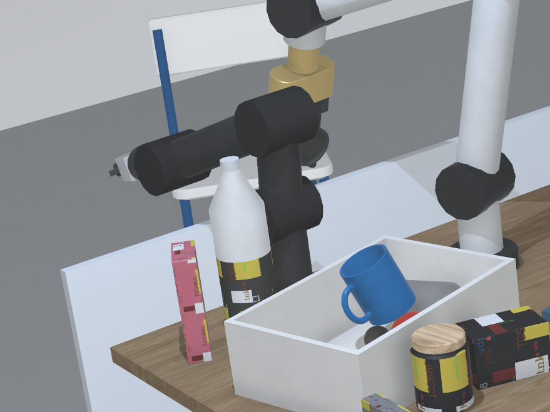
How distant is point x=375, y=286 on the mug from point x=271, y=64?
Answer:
approx. 5.08 m
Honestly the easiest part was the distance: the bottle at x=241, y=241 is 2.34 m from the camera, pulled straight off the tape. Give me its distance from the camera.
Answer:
2.34 m
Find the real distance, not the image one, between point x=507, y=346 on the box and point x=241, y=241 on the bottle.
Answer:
approx. 0.45 m
